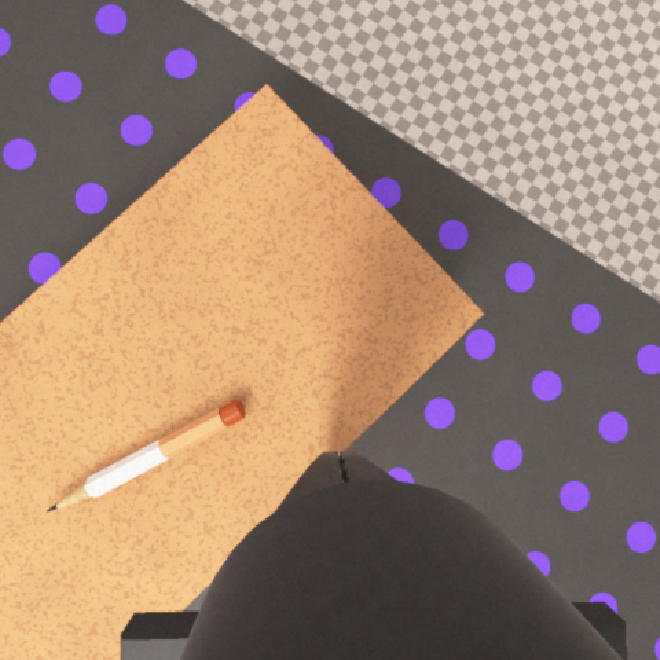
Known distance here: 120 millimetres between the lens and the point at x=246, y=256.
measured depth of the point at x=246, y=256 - 120 millimetres.
